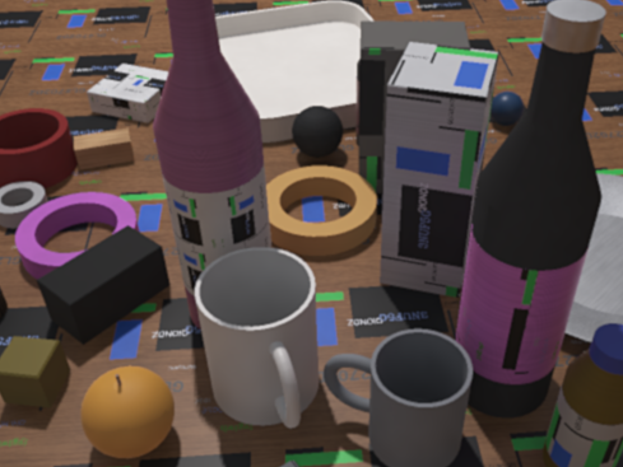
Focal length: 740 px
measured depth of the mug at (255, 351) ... 19.6 inches
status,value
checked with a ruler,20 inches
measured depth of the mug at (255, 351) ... 20 inches
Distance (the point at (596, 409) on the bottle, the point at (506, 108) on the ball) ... 18.9 inches
